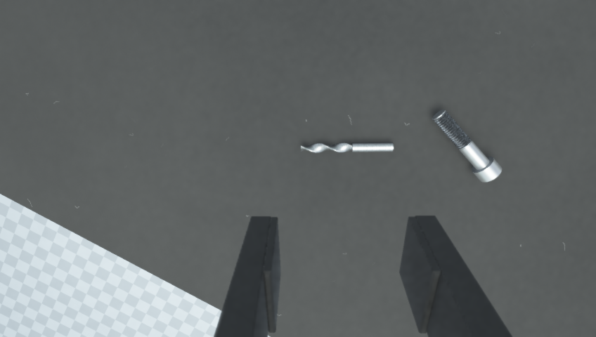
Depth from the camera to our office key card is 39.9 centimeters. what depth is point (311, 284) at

27.1 centimeters

